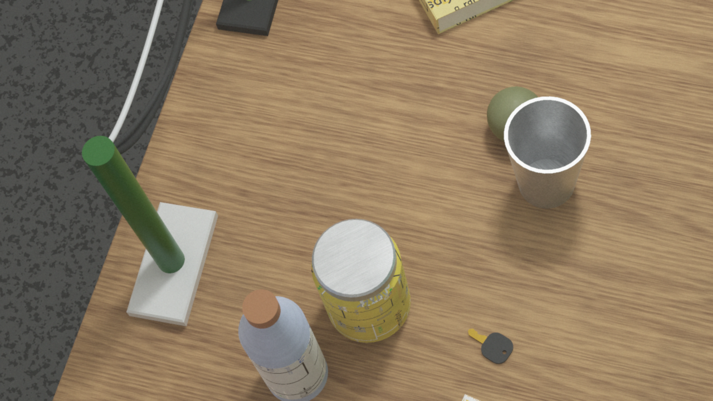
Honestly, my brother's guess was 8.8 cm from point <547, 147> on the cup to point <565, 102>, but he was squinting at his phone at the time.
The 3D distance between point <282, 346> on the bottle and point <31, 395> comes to 126.5 cm.
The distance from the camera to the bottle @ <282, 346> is 114.8 cm.
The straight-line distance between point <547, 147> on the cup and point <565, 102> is 8.3 cm.
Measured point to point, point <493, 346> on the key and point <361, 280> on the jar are 16.6 cm apart.
